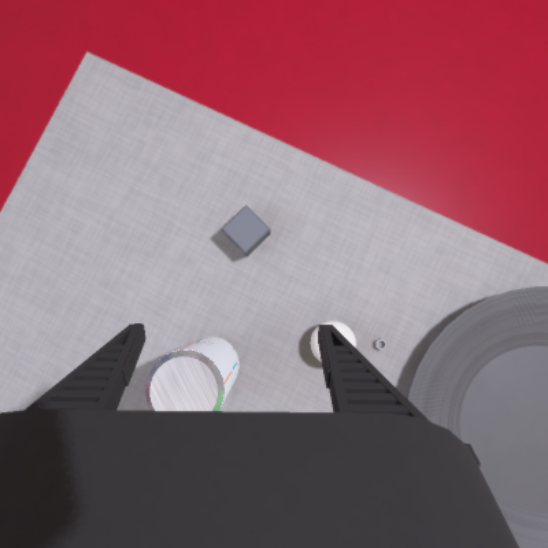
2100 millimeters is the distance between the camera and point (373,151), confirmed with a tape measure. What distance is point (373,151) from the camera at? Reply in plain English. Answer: Seen from the camera, point (373,151) lies at a depth of 2100 millimeters.
